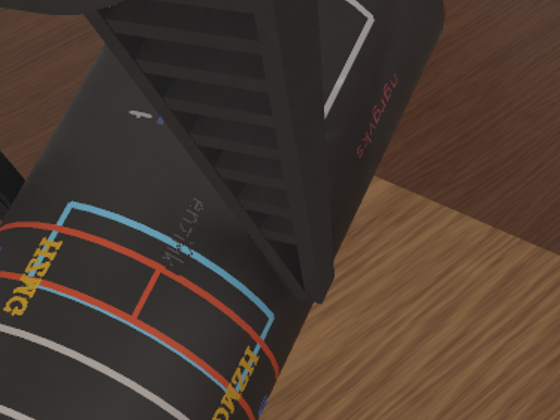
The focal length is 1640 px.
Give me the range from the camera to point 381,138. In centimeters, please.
28.3 cm
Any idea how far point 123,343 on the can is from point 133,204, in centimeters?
2.3 cm
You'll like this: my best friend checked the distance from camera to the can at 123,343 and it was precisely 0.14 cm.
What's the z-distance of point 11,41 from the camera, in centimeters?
279.1 cm
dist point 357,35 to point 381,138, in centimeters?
1.9 cm
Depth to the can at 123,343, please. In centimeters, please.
Roughly 24.5 cm. The 0.14 cm figure must have the wrong number or unit.
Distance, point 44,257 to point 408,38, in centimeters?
7.6 cm
